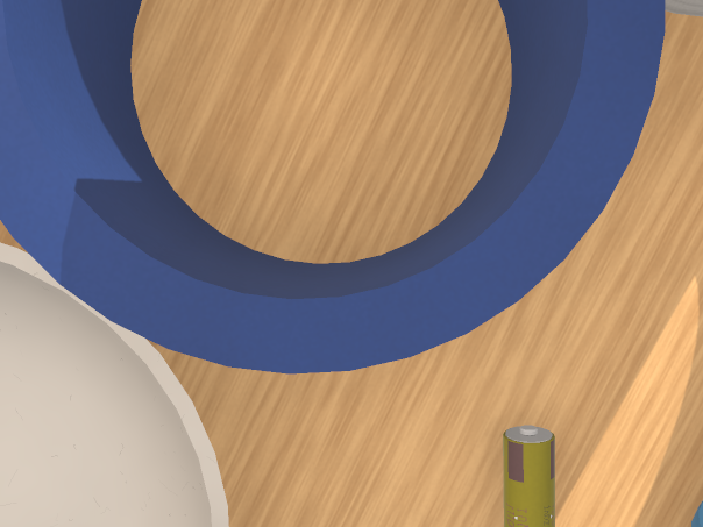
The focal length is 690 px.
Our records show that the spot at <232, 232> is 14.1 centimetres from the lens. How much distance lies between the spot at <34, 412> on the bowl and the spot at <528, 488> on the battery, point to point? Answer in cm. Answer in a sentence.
The Euclidean distance from the spot at <34, 412> on the bowl to the spot at <528, 488> on the battery measures 10 centimetres.

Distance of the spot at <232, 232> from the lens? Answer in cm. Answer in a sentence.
Measured from the camera, the spot at <232, 232> is 14.1 centimetres away.

